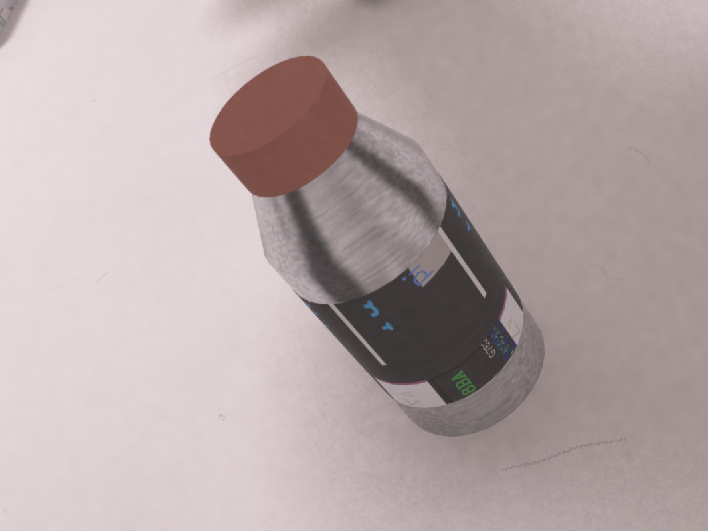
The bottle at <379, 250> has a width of 4.3 cm.
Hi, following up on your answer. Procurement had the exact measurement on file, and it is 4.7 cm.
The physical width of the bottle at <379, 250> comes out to 4.7 cm.
